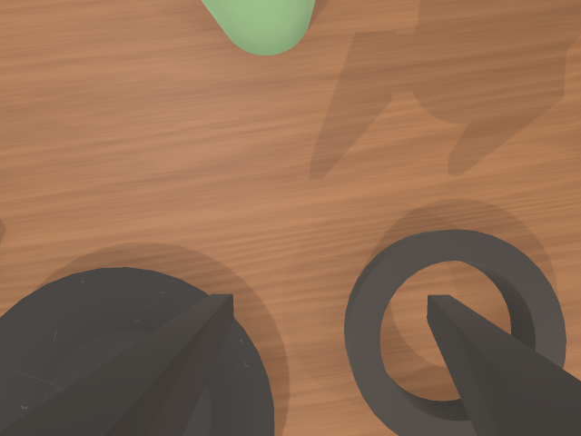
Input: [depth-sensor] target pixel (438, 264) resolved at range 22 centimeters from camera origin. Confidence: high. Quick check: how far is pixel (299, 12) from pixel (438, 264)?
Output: 15 centimeters.
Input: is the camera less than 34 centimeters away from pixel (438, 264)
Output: Yep.
